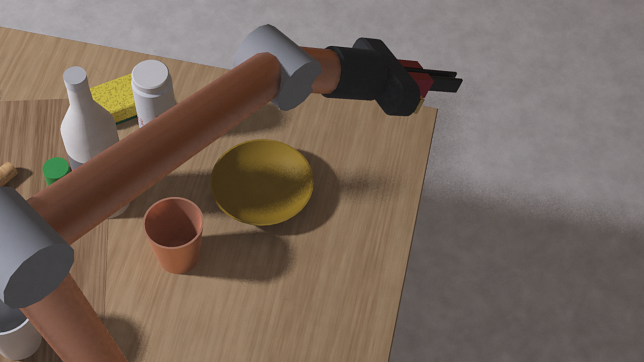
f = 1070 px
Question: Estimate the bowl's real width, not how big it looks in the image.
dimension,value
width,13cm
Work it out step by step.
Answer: Physical size ≈ 13.0 cm (as stated)
So the width is 13.0 cm.
